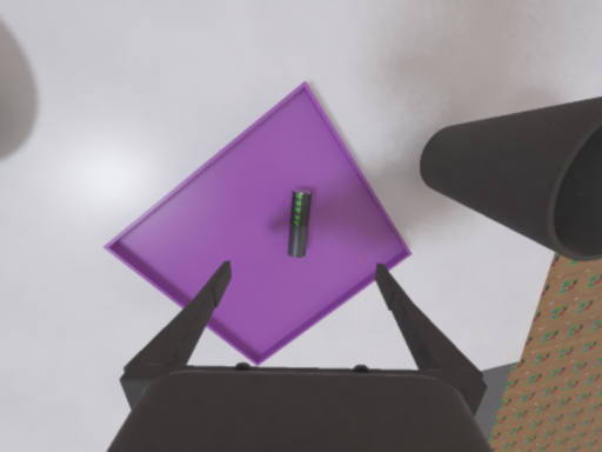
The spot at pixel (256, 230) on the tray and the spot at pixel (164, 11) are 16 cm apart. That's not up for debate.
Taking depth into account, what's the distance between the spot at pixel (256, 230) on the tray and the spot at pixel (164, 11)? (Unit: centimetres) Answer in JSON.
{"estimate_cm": 16}
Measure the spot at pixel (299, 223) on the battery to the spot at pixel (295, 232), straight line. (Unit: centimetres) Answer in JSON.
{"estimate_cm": 0.9}
